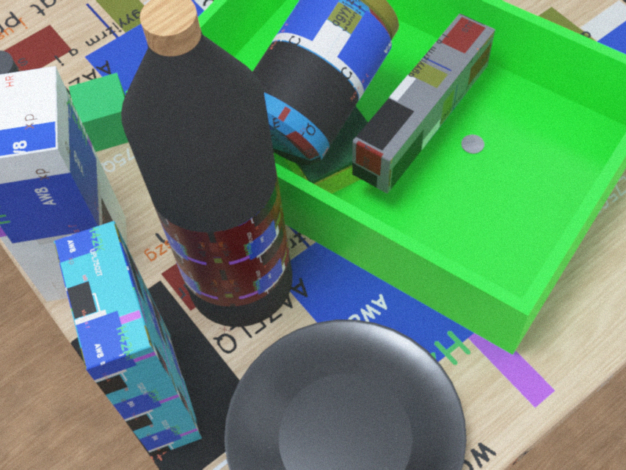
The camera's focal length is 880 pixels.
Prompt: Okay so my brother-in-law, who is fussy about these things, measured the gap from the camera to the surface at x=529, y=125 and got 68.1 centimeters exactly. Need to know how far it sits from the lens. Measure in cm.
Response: 68.1 centimeters.

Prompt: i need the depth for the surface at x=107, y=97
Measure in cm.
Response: 67 centimeters.

